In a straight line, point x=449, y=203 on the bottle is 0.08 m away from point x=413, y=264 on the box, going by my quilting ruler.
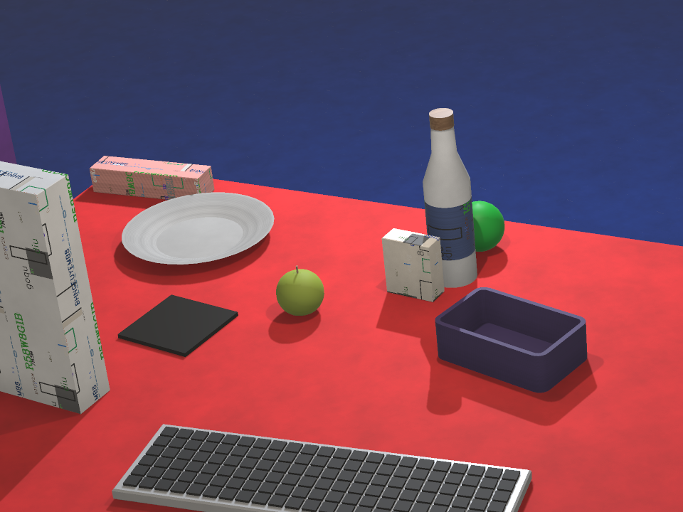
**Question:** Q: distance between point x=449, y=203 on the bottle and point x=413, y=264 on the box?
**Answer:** Straight line: 0.08 m.

